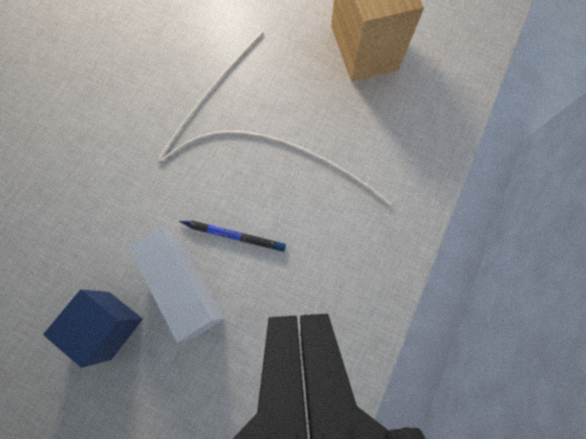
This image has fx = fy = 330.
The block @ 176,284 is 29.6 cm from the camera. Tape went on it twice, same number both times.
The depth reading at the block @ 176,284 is 29.6 cm.
